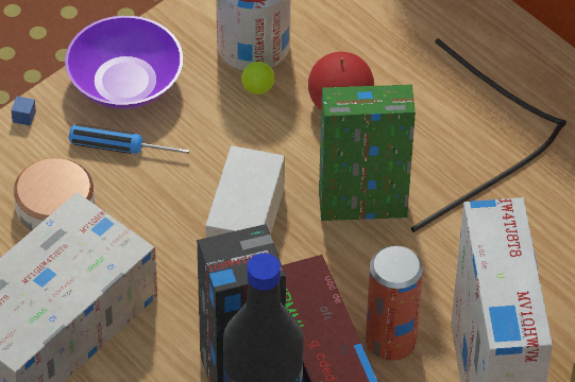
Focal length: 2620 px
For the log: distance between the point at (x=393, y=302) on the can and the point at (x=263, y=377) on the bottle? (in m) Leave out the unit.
0.2

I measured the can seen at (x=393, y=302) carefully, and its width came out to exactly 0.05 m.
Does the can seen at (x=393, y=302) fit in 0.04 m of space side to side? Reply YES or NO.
NO

